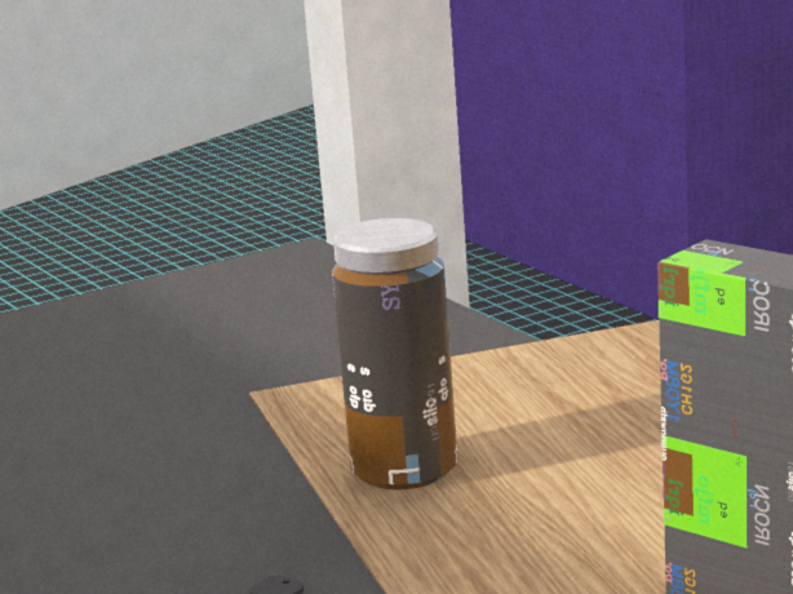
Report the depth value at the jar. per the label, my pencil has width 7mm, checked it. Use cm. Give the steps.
True size ~ 6.1 cm
Edges: (339, 359), (450, 348)
Apparent size = sqrt((450 - 339)**2 + (359 - 348)**2) = 112 px
Focal length ~ 2060 px
Distance = focal length * true size / apparent size = 2060 * 6.1 / 112 = 112.2 cm
